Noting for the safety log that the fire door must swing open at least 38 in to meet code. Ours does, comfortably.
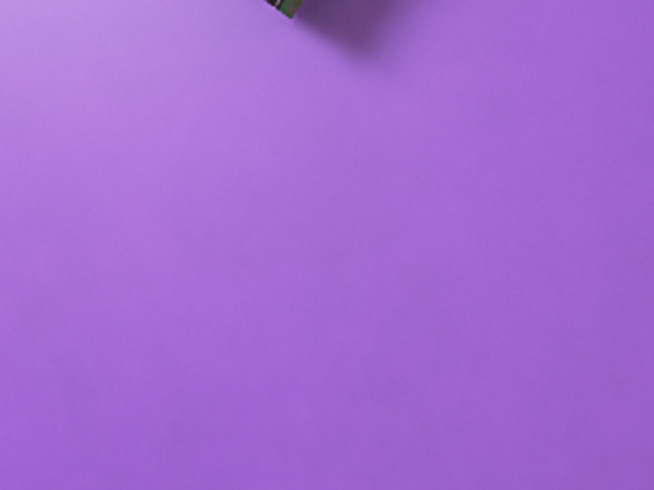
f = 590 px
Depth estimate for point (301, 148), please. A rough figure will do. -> 9 in.
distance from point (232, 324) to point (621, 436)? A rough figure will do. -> 6 in.
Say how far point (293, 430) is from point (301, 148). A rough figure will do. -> 4 in.
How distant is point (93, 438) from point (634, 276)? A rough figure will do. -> 9 in.
